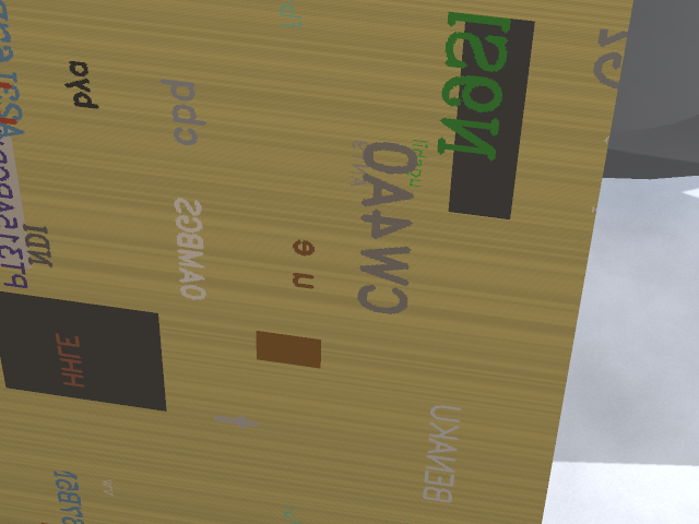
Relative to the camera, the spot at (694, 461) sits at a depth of 56 centimeters.
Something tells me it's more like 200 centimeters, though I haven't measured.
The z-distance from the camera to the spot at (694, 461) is 56 centimeters.
